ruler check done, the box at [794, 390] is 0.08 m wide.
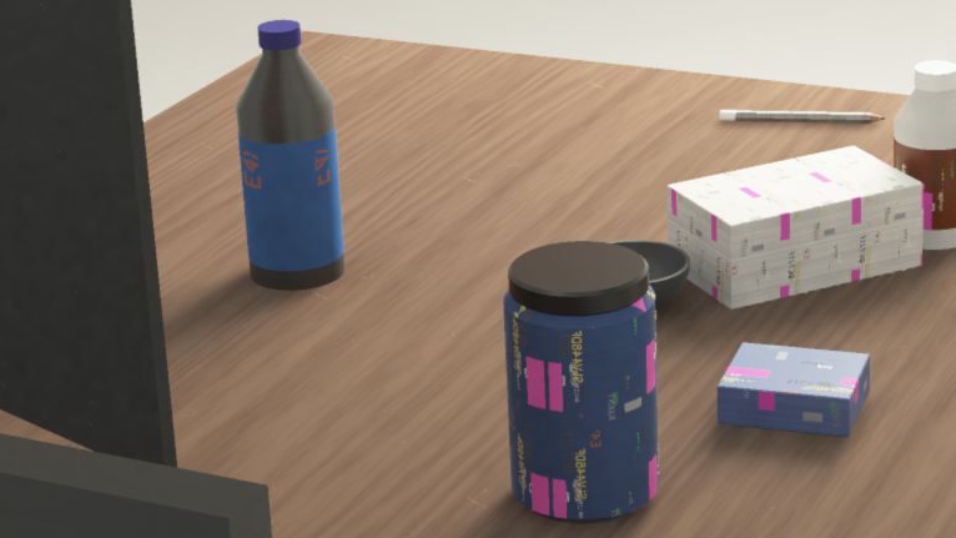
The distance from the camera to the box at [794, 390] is 1.42 m.
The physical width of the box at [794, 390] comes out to 0.08 m.
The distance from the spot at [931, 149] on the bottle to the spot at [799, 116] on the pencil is 0.26 m.
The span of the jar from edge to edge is 0.07 m.
